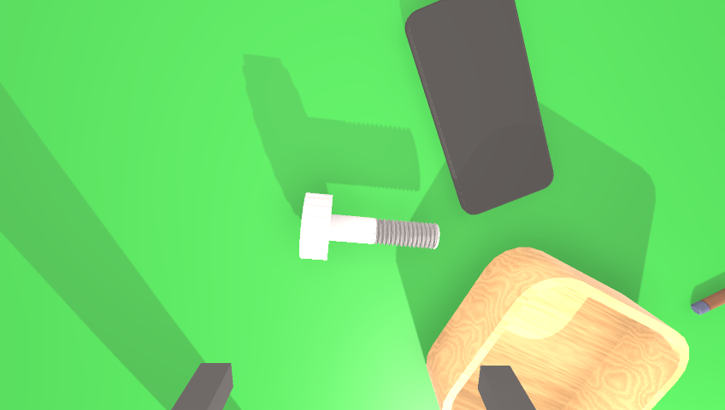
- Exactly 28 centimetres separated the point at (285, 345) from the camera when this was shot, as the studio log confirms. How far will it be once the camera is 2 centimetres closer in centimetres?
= 26
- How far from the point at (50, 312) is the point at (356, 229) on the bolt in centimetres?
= 24
